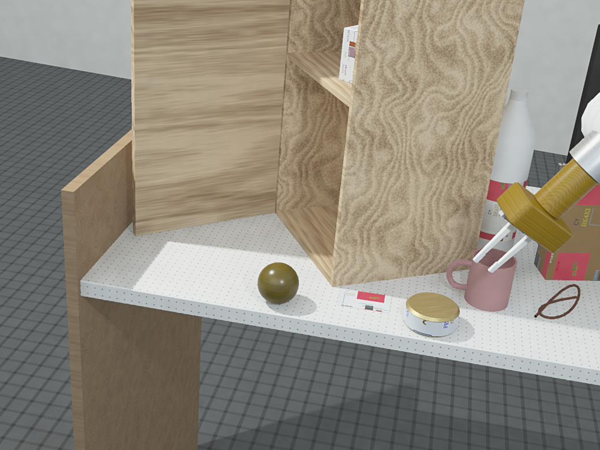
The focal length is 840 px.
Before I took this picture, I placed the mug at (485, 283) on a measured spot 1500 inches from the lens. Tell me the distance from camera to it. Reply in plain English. Roughly 53.3 inches. The 1500 inches figure must have the wrong number or unit.
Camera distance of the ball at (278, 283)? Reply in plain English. Depth: 51.3 inches.
